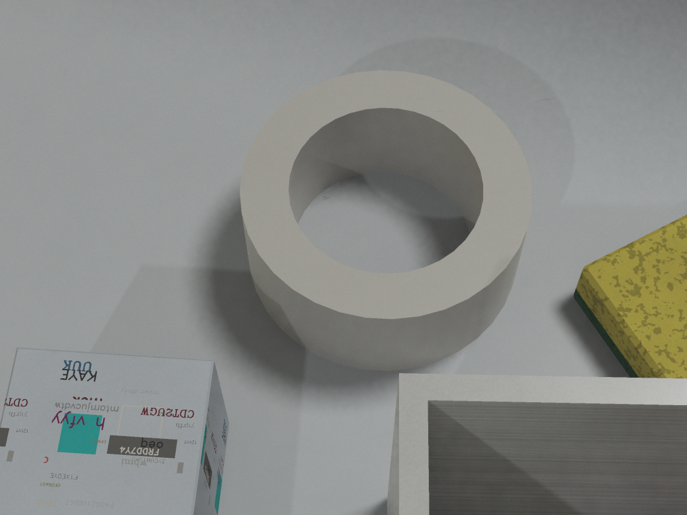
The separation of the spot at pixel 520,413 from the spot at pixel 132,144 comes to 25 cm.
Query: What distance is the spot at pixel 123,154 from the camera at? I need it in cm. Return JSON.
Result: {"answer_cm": 53.4}
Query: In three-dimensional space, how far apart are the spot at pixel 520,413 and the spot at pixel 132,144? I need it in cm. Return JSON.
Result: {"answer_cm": 25}
